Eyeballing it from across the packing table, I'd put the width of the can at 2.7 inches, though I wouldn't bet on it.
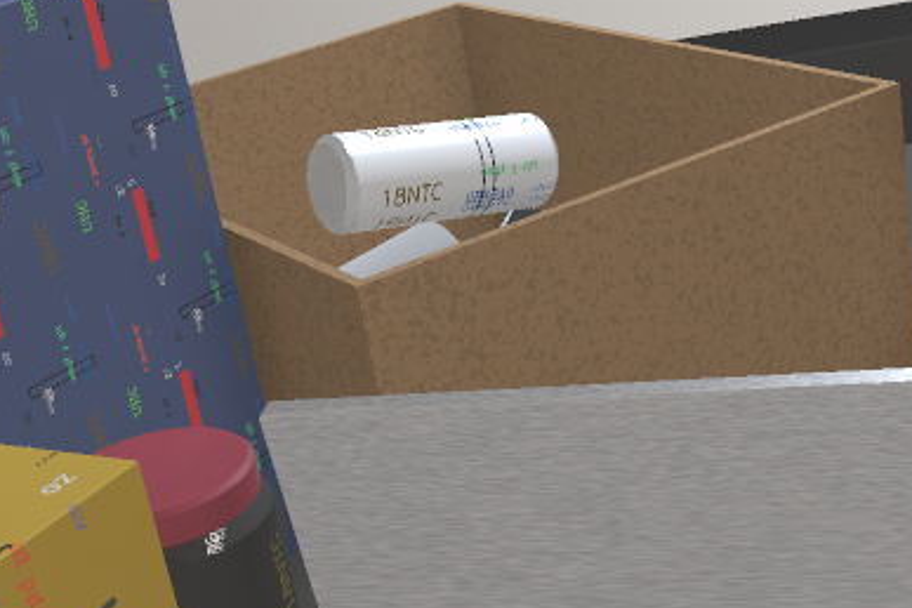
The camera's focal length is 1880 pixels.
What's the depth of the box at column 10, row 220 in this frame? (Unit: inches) 30
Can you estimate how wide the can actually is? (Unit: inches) 2
